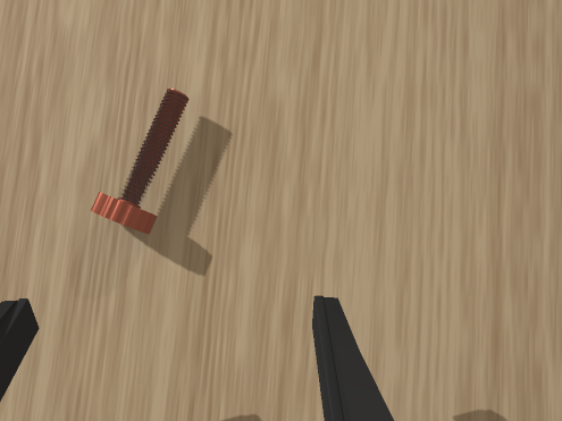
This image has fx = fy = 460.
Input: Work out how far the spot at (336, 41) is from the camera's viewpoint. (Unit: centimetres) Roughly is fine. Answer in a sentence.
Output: It's roughly 16 centimetres from the lens.
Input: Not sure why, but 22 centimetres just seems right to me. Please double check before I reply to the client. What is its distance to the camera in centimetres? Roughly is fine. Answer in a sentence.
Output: It's roughly 16 centimetres from the lens.
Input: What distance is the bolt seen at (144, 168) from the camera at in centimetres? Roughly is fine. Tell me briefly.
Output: 14 centimetres, roughly.
